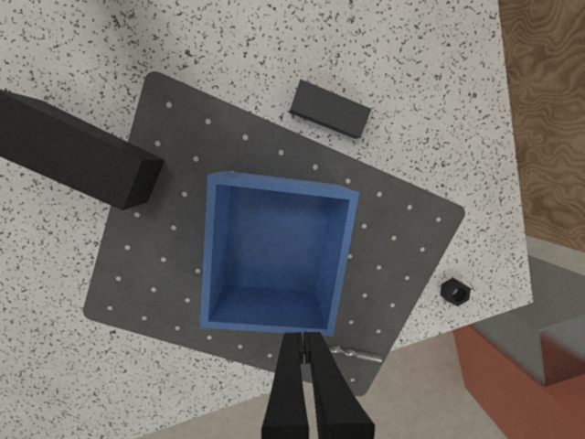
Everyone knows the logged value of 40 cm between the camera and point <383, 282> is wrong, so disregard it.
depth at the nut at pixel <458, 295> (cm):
36.1
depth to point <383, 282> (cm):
35.5
